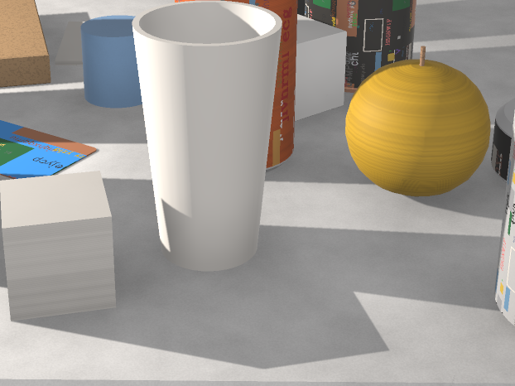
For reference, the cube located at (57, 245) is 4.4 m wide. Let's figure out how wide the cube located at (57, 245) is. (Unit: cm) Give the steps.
4.4 m can't be right, so I'll go by the picture.
Depth ≈ 42.3 cm
Edge pixels: (4, 250), (111, 240)
Size in pixels = √((111 - 4)² + (250 - 240)²) = 107 px
Focal length ≈ 1020 px
Real size = depth · size in pixels / focal length = 42.3 · 107 / 1020 = 4.4 cm
